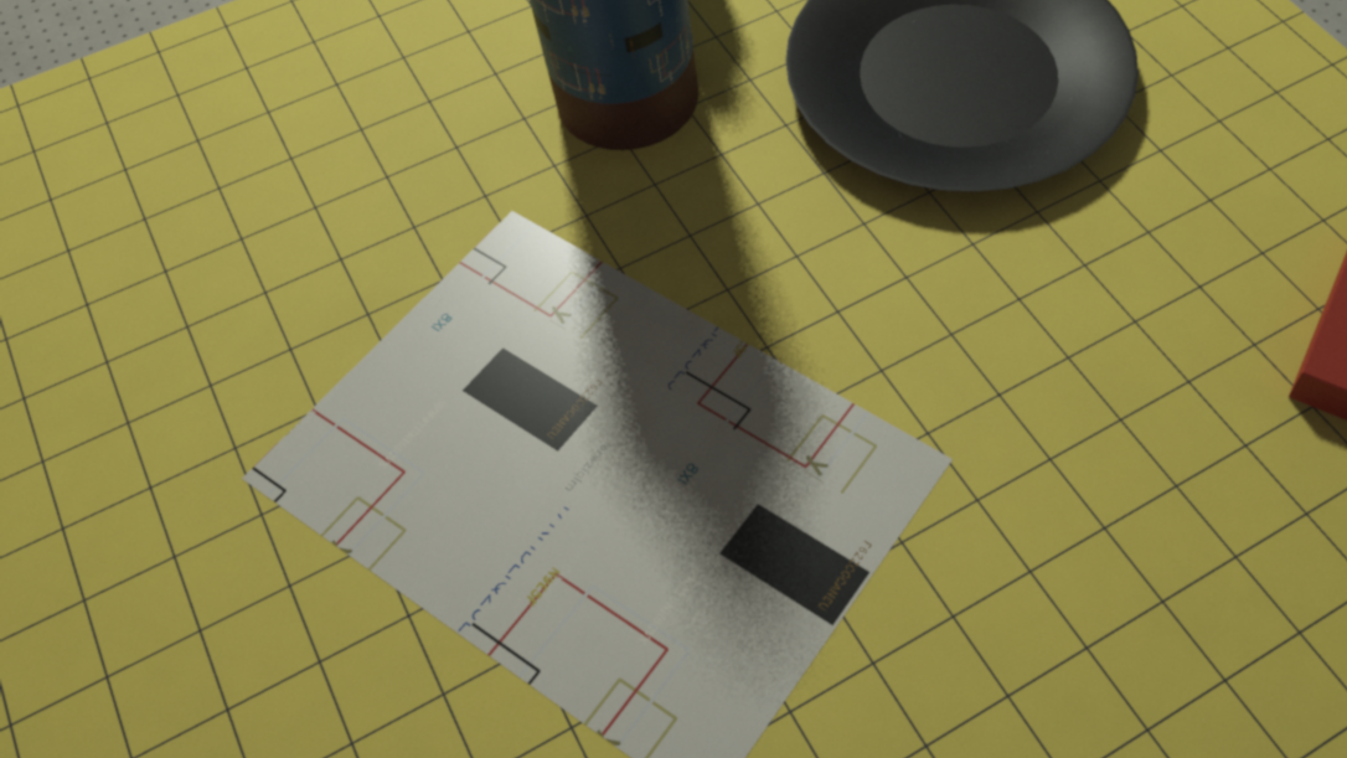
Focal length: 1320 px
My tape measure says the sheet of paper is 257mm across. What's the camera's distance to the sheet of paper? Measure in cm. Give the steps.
True size ≈ 25.7 cm (your figure)
Endpoints: (475, 644), (702, 319)
Size in pixels = sqrt((702 - 475)^2 + (644 - 319)^2) = 396 px
Depth = focal length * true size / size in pixels = 1320 * 25.7 / 396 = 85.7 cm
